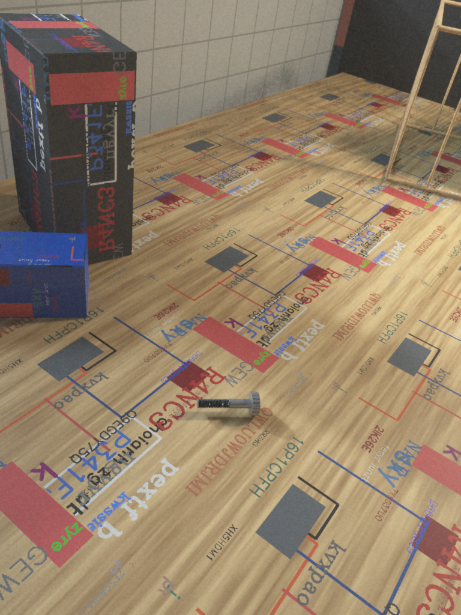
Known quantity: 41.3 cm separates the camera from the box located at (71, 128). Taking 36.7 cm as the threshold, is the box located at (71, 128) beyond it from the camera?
Yes.

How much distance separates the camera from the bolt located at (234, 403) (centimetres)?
37.8 cm.

